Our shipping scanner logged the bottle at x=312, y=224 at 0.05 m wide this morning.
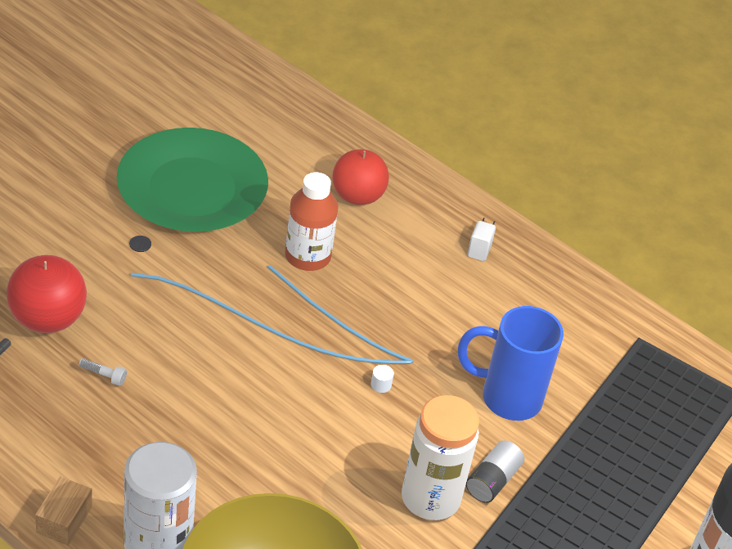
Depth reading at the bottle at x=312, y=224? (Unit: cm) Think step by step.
Real size: about 5.0 cm (from the question)
Edge pixels: (289, 218), (335, 224)
Size in pixels = sqrt((335 - 289)^2 + (224 - 218)^2) = 46 px
Focal length: about 1650 px
Distance from the camera = focal length * real size / size in pixels = 1650 * 5.0 / 46 = 179.3 cm
